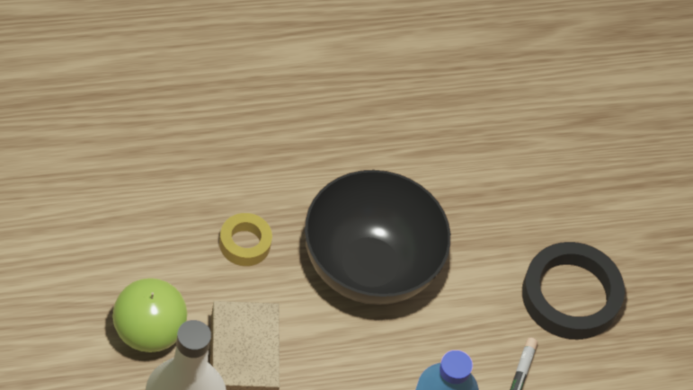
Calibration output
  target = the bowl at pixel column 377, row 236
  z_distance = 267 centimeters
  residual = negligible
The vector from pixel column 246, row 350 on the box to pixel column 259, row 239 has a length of 16 centimeters.
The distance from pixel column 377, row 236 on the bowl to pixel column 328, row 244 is 6 centimeters.
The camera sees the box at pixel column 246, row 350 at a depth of 254 centimeters.
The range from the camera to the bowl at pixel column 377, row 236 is 267 centimeters.
